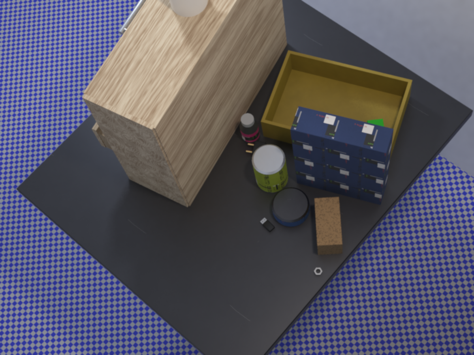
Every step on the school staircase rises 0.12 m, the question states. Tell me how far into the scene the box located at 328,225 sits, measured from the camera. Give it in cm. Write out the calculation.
Real size ~ 5.3 cm
Edge pixels: (316, 226), (340, 225)
Size in the image = sqrt((340 - 316)**2 + (226 - 225)**2) = 24 px
Focal length ~ 830 px
Distance = focal length * real size / size in the image = 830 * 5.3 / 24 = 183.3 cm
